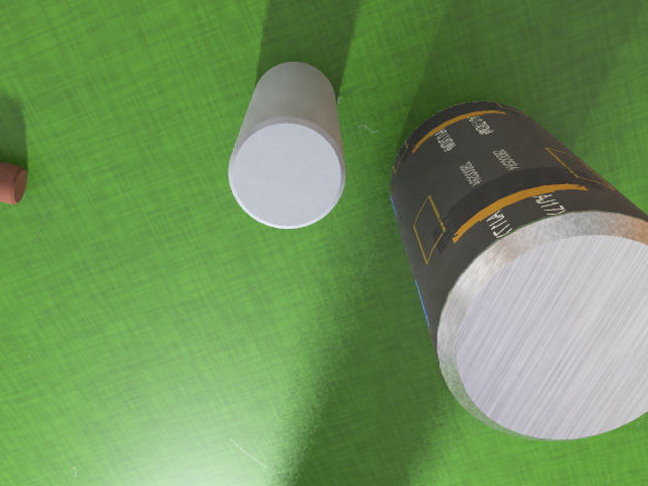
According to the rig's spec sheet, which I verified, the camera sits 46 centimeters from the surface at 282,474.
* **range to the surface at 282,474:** 46 centimeters
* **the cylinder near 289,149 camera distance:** 24.7 centimeters
